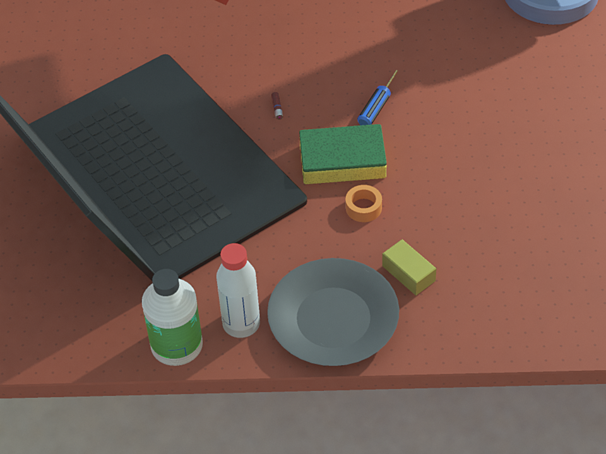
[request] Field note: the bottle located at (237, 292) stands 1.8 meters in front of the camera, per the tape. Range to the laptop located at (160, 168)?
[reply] roughly 2.04 meters
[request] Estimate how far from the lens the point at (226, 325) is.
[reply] roughly 1.87 meters
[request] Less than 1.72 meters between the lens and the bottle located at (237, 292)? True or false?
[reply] false
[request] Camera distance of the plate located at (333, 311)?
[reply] roughly 1.89 meters
